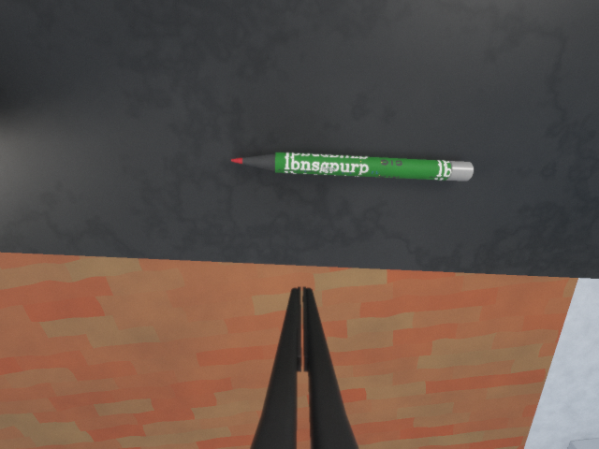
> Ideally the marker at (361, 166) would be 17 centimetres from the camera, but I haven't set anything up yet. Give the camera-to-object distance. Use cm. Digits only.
18.1
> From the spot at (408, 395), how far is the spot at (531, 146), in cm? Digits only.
23.7
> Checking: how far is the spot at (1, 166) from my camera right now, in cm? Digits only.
18.6
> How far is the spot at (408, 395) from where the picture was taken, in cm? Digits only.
28.5
